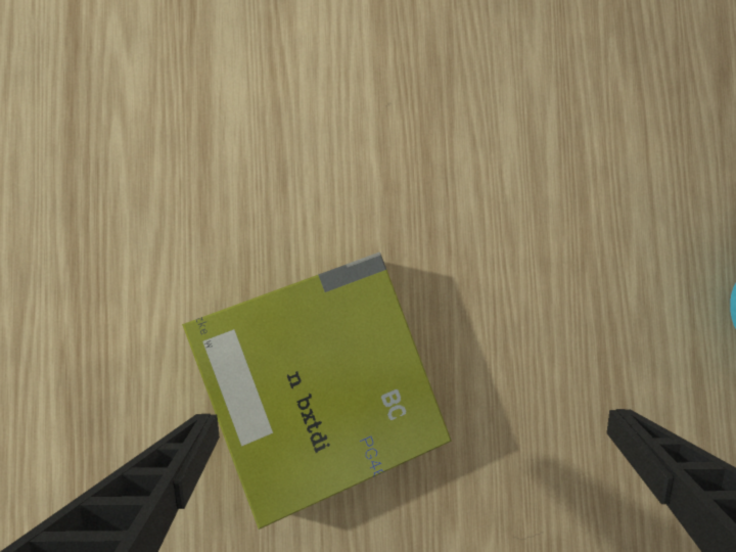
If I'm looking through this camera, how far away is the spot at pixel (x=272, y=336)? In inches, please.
7.9 inches
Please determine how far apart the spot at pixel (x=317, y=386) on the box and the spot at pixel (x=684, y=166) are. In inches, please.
8.6 inches
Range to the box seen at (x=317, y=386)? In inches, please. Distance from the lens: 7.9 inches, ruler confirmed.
7.9 inches
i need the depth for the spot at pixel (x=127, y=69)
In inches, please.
8.7 inches
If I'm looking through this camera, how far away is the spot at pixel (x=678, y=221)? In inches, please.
10.4 inches
